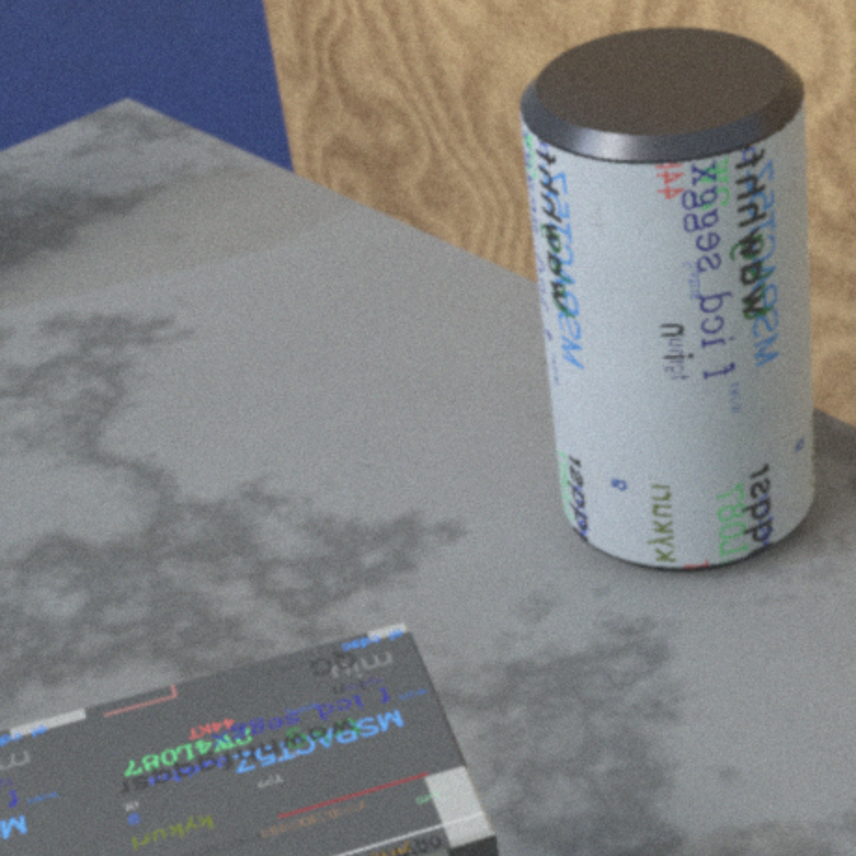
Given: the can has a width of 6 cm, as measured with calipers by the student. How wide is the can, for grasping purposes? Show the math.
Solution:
Real size ≈ 6.0 cm (from the question)
Answer: 6.0 cm
